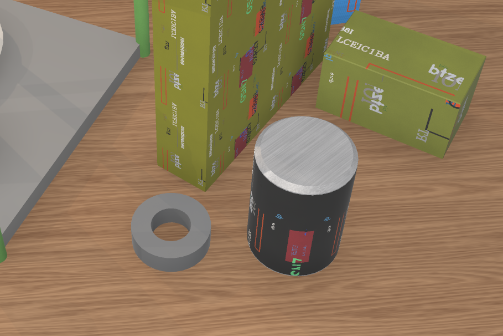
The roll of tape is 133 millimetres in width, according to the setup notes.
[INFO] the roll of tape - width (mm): 133
